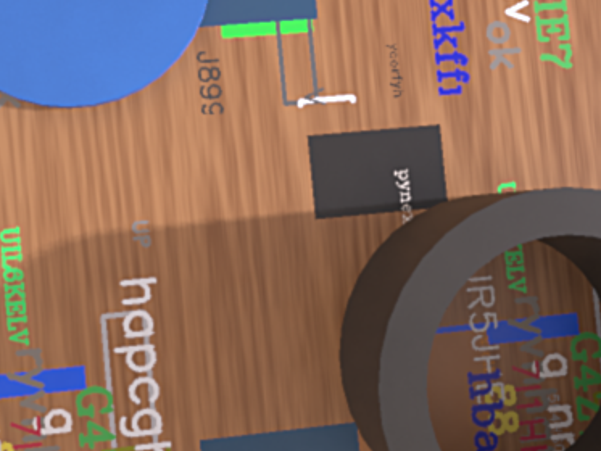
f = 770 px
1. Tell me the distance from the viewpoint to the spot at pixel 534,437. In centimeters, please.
25.3 centimeters, roughly.
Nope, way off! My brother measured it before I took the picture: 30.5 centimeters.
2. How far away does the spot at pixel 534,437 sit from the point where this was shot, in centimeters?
30.5 centimeters from the camera.
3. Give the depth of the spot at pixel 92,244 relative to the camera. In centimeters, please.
The camera is 27.9 centimeters from the spot at pixel 92,244.
